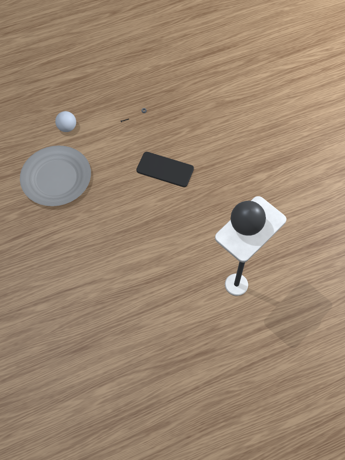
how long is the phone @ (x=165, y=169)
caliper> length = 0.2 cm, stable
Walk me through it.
0.2 cm can't be right, so I'll go by the picture.
Depth ≈ 155.1 cm
Edges: (139, 161), (190, 177)
Size in pixels = √((190 - 139)² + (177 - 161)²) = 53 px
Focal length ≈ 580 px
Physical size = depth · size in pixels / focal length = 155.1 · 53 / 580 = 14.2 cm
